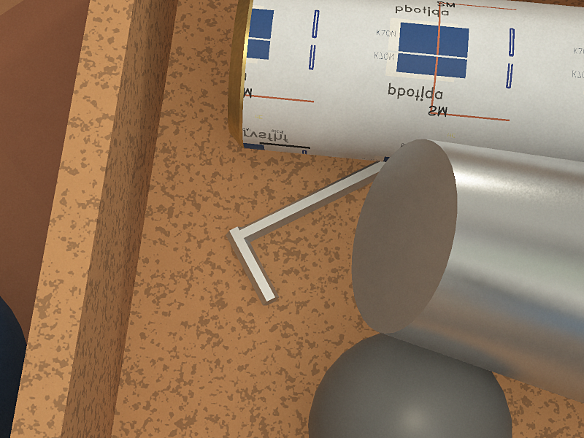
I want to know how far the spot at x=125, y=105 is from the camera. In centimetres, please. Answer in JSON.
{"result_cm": 31}
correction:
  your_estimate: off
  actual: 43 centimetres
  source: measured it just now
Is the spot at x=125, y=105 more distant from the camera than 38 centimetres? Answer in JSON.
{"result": true}
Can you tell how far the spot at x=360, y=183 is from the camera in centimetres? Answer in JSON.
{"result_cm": 50.4}
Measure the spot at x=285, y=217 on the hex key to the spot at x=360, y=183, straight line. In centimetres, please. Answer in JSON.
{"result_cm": 3.8}
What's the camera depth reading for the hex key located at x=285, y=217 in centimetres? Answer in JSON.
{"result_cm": 49.7}
